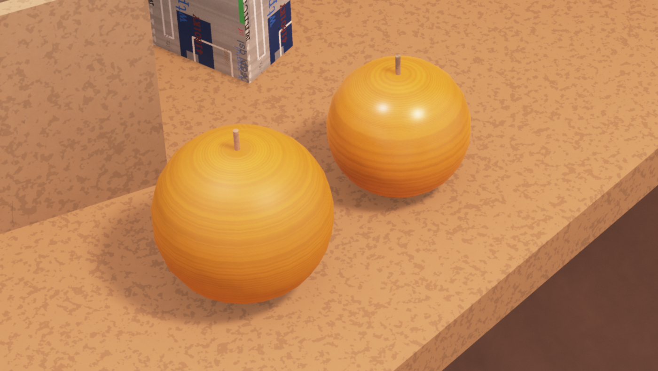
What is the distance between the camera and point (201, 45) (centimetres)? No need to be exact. Around 97 cm
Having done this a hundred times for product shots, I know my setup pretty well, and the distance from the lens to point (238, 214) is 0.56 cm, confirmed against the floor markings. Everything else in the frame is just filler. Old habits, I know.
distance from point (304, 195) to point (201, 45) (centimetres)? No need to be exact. Around 19 cm
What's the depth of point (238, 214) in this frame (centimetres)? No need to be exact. It looks closer to 79 cm, so I'd double-check that 0.56 cm.
